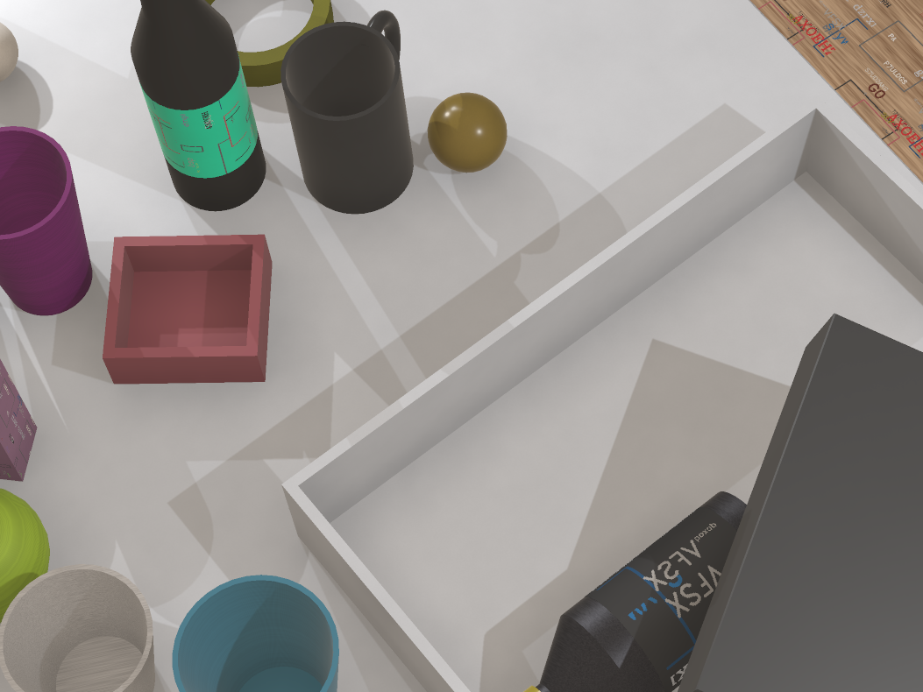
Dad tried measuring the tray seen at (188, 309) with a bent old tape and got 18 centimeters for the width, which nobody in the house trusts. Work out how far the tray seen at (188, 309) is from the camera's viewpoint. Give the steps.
Real span ≈ 9.6 cm
Endpoints: (107, 310), (269, 308)
Span in pixels = √((269 - 107)² + (310 - 308)²) = 162 px
Focal length ≈ 2190 px
Depth = focal length × real span / span in pixels = 2190 × 9.6 / 162 = 129.8 cm
